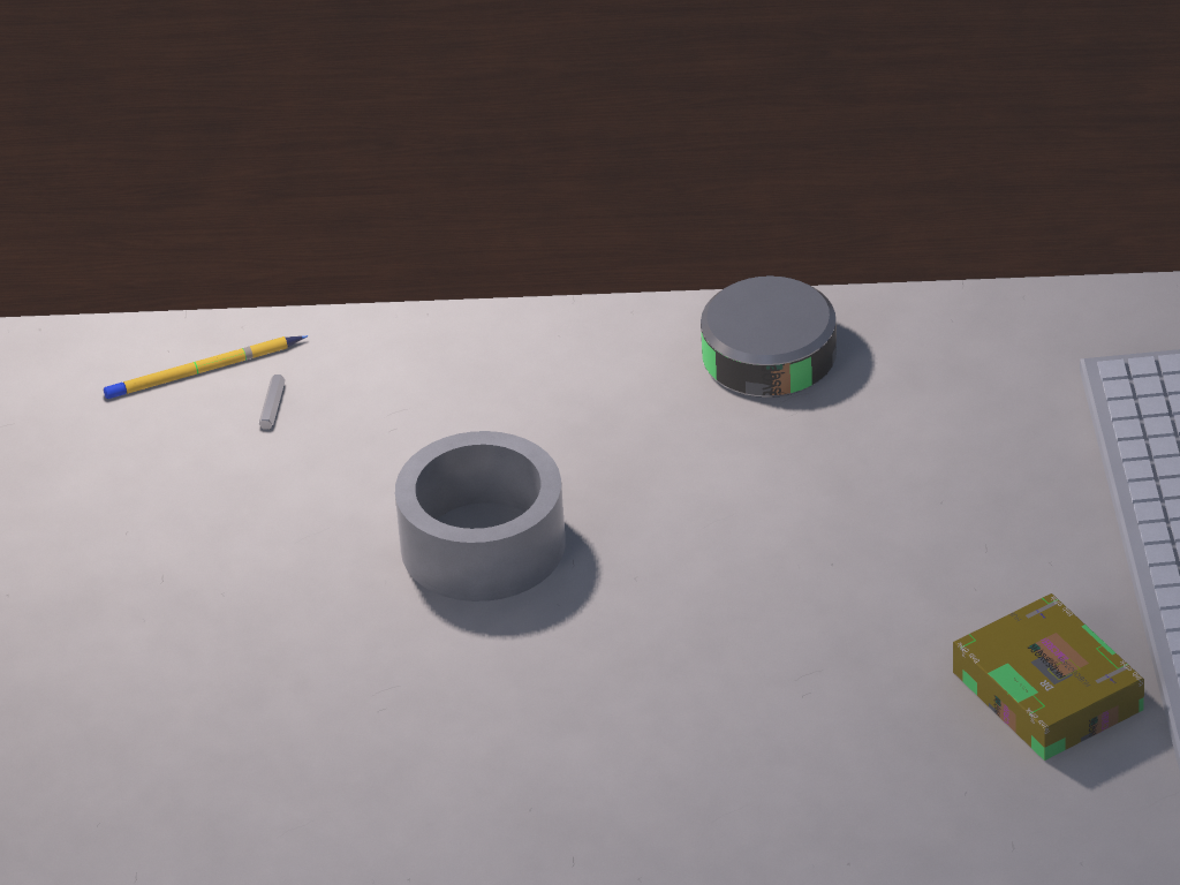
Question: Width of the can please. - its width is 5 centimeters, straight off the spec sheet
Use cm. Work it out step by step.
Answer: Physical span = 5.0 cm (given)
There's nothing to calculate: the width is 5.0 cm.
